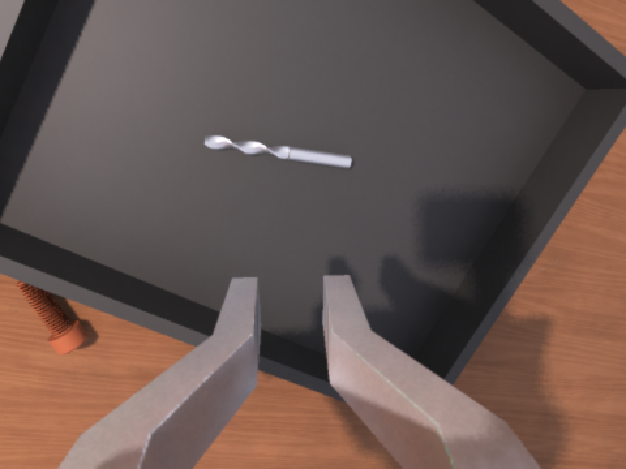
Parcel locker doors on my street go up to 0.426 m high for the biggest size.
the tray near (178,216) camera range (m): 0.215
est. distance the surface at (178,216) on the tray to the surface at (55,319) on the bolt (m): 0.075
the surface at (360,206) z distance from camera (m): 0.236
